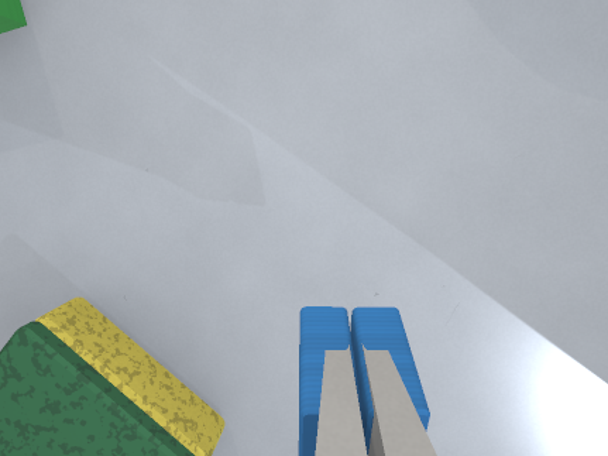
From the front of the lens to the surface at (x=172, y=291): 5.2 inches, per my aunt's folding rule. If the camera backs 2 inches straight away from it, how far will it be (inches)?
7.2 inches
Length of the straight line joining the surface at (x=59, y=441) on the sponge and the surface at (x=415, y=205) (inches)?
approx. 4.5 inches
